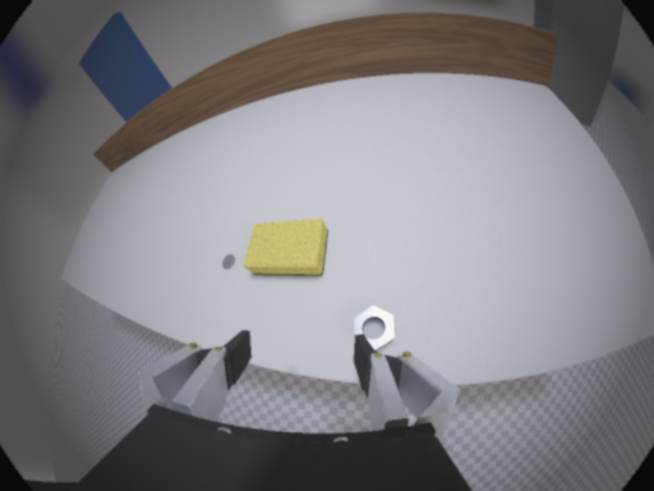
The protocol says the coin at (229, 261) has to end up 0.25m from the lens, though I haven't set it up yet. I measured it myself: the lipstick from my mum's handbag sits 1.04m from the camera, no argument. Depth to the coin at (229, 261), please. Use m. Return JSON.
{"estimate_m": 0.33}
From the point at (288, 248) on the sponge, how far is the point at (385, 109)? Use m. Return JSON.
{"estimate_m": 0.35}
